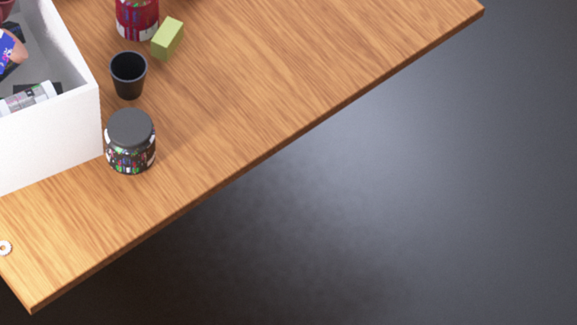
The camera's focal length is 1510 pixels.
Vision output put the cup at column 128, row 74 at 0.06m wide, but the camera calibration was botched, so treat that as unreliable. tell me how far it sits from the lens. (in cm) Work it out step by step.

True size ≈ 6.4 cm
Endpoints: (110, 75), (145, 75)
Apparent size = 145 - 110 = 35 px
Distance from the camera = focal length · true size / apparent size = 1510 · 6.4 / 35 = 276.1 cm
